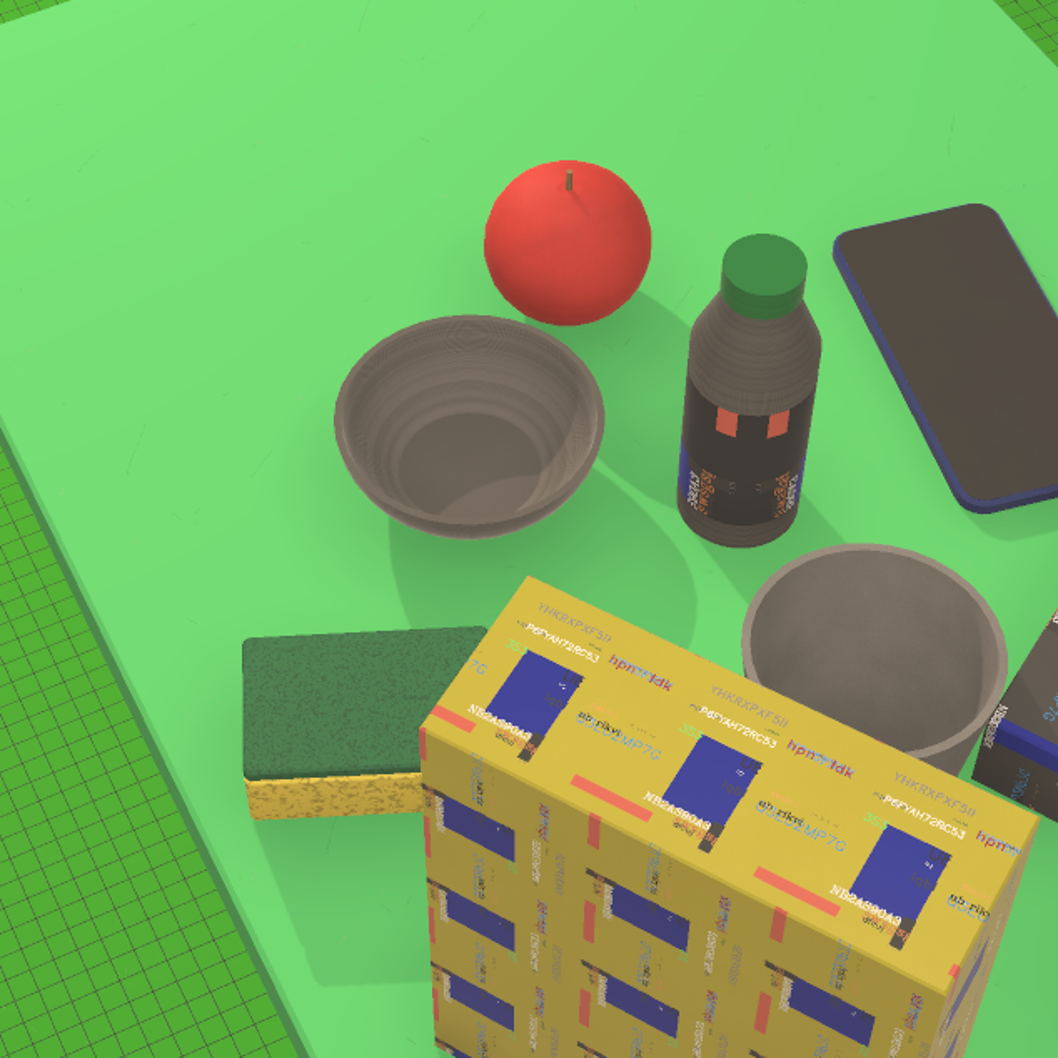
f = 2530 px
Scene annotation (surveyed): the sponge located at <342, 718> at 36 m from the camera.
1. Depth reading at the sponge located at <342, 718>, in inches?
It looks closer to 36 inches, so I'd double-check that 36 m.
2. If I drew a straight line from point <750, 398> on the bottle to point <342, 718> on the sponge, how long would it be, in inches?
roughly 7.4 inches
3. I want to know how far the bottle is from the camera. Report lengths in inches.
roughly 36.3 inches
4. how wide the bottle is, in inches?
roughly 1.8 inches
